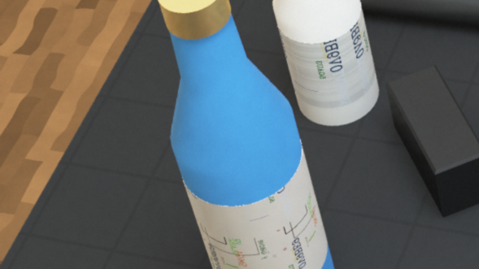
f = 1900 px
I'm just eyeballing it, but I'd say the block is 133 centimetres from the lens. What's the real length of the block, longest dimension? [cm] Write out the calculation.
Distance ≈ 103.8 cm
Edge pixels: (406, 75), (475, 204)
Span in the image = √((475 - 406)² + (204 - 75)²) = 146 px
True span = distance · span in the image / focal length = 103.8 · 146 / 1900 = 8.0 cm
